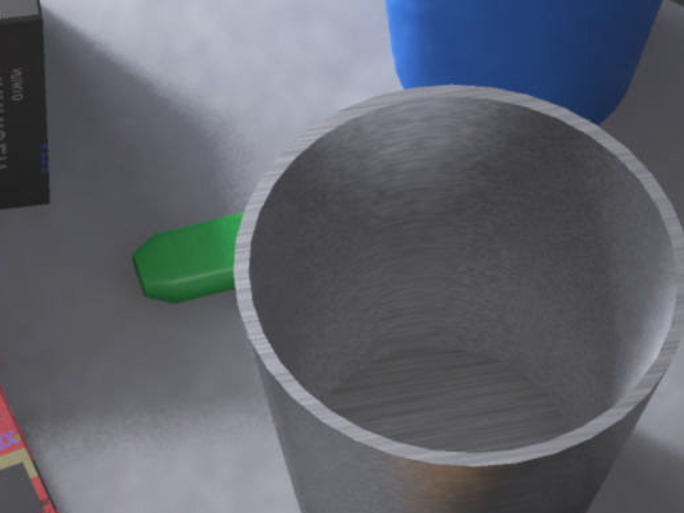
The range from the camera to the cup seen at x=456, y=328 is 0.902 m.
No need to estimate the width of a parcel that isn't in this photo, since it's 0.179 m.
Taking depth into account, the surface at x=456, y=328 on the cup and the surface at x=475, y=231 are 0.031 m apart.
